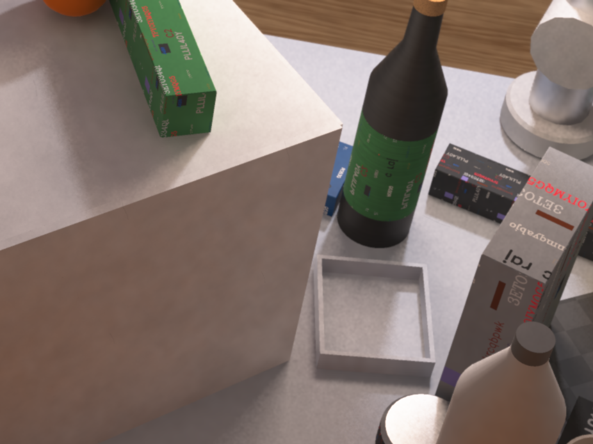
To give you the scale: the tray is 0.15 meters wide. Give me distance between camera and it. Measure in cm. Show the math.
Actual size = 15.0 cm (given)
Edge pixels: (314, 311), (431, 320)
Size in the image = √((431 - 314)² + (320 - 311)²) = 117 px
Focal length ≈ 1720 px
Distance from the camera = focal length · actual size / size in the image = 1720 · 15.0 / 117 = 220.5 cm
